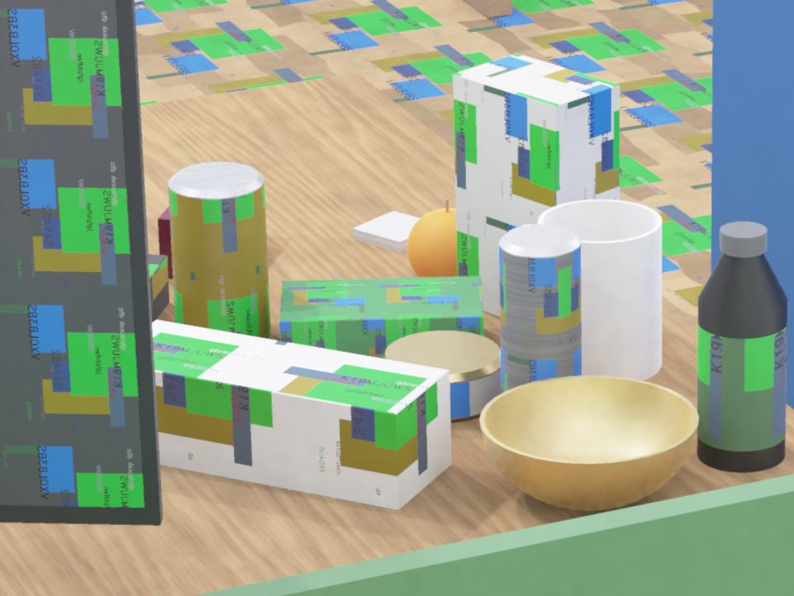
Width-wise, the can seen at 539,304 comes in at 5 centimeters.
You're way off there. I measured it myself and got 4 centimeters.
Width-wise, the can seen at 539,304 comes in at 4 centimeters.
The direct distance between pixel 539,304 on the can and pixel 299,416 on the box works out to 13 centimeters.
